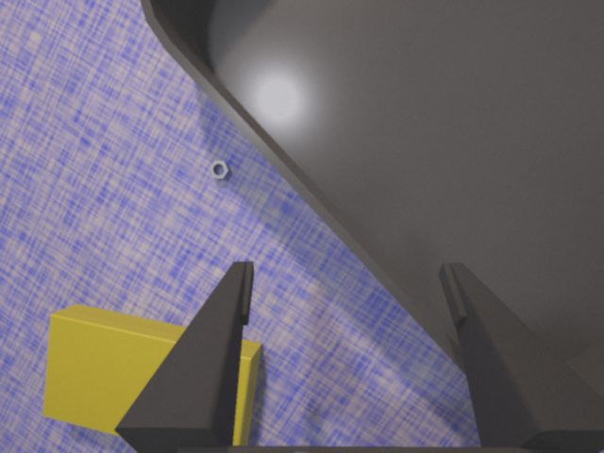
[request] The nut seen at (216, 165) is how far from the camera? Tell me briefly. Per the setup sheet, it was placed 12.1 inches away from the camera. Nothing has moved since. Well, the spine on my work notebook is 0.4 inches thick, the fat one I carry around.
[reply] I'll go with the given 12.1 inches.
